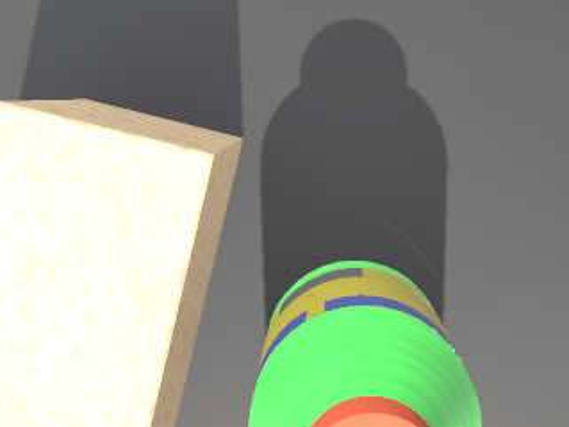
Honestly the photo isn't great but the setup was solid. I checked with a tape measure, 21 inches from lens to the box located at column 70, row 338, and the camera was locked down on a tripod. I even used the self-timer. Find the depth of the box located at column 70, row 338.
21 inches

